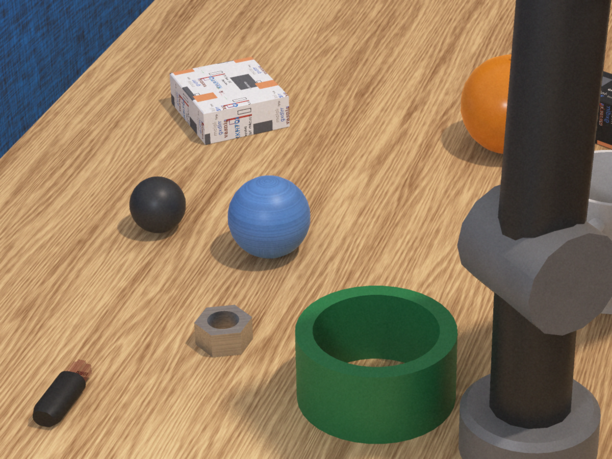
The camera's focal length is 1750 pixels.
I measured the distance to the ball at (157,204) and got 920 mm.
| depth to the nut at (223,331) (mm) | 836 |
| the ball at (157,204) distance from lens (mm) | 920 |
